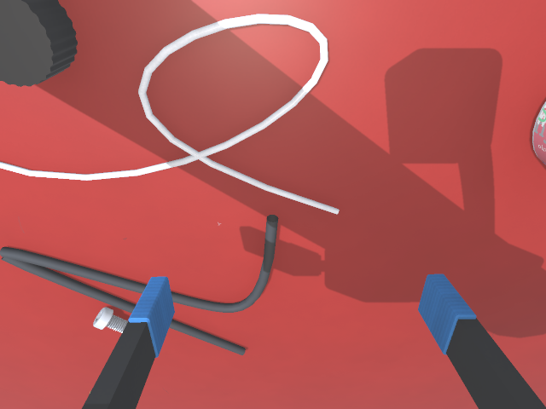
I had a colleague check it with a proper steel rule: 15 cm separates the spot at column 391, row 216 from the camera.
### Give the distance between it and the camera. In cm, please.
15

